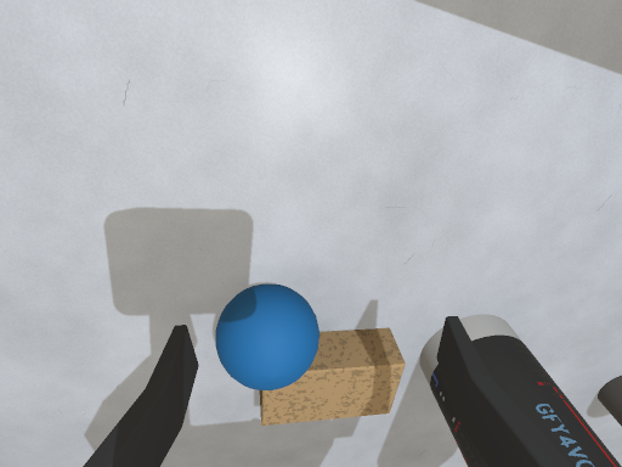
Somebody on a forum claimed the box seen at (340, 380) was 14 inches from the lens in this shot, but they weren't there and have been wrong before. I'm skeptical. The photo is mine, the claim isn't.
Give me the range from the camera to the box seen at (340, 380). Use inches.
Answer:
~7.2 inches
